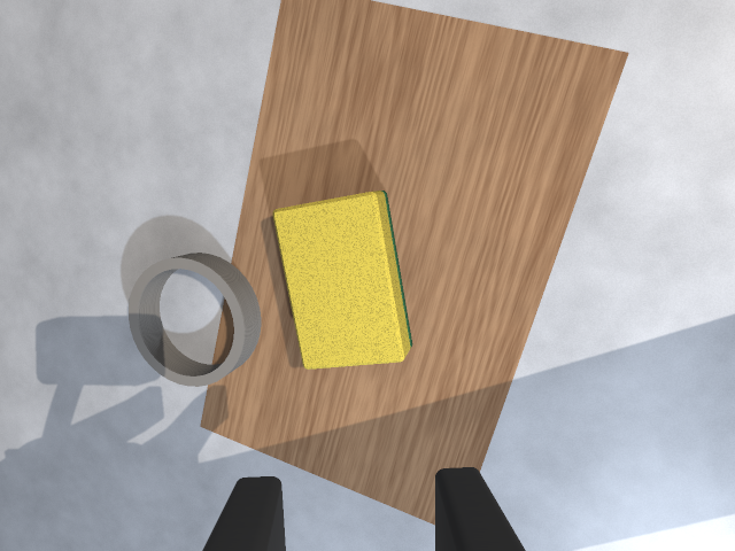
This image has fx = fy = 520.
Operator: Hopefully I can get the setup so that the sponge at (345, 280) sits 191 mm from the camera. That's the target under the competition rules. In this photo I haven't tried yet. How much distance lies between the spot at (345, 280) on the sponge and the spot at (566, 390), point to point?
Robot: 151 mm
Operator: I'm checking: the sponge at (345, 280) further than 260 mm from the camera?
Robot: yes
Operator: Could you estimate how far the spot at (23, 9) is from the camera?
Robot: 375 mm
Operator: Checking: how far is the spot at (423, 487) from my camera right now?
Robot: 357 mm
